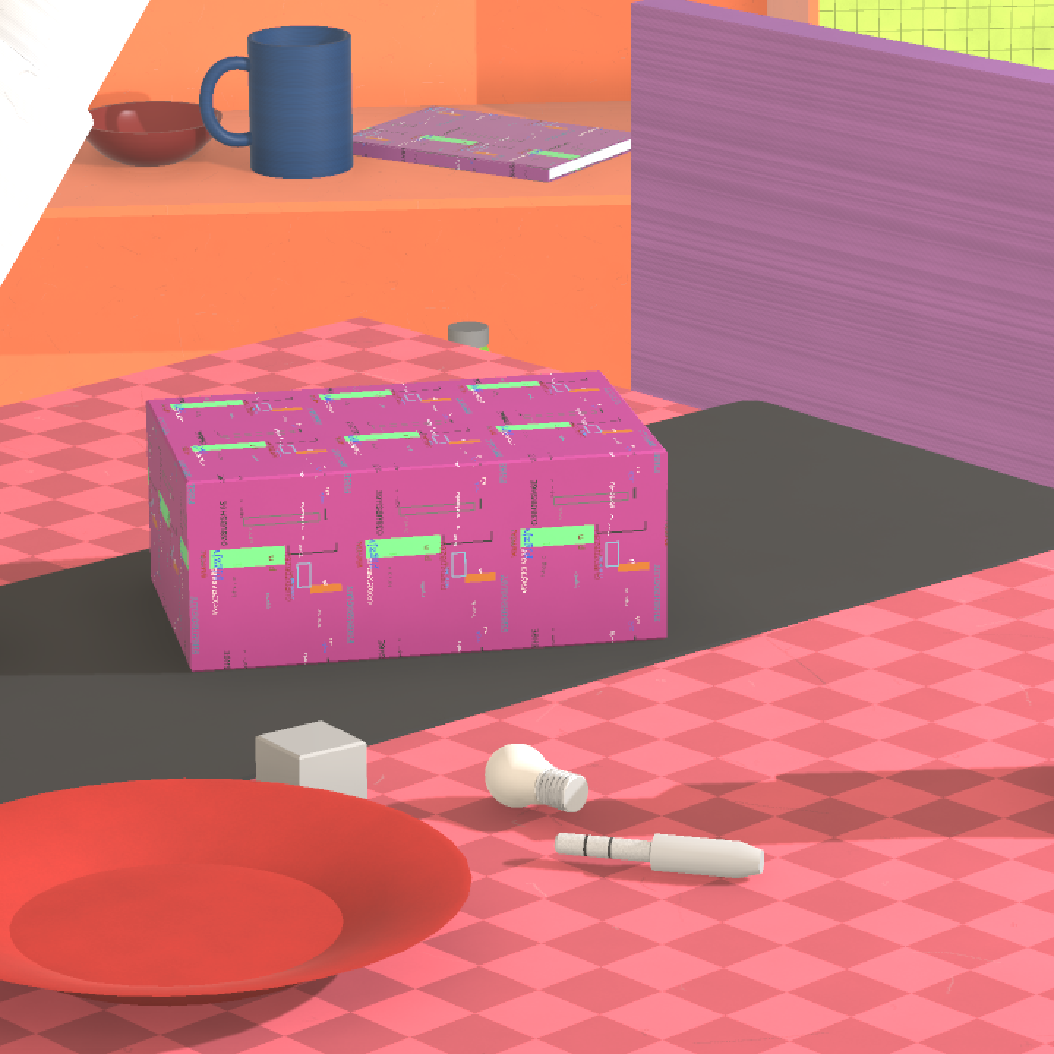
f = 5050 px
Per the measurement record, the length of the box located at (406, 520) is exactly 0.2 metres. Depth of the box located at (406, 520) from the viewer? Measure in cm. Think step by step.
Actual span ~ 20.0 cm, as given
Edges: (150, 537), (667, 503)
Span in pixels = sqrt((667 - 150)**2 + (537 - 503)**2) = 518 px
Distance from the camera = focal length * actual span / span in pixels = 5050 * 20.0 / 518 = 195.0 cm
